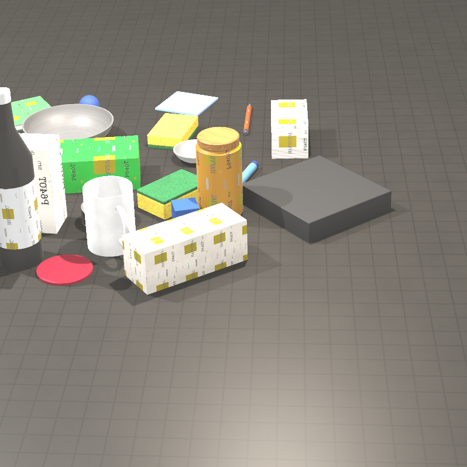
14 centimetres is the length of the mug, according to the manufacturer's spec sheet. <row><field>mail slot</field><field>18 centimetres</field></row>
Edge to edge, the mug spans 8 centimetres.
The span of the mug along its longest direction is 14 centimetres.
